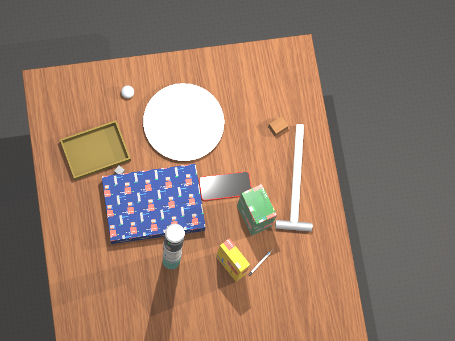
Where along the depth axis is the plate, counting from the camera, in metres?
3.9
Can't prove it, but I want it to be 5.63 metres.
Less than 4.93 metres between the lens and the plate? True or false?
true
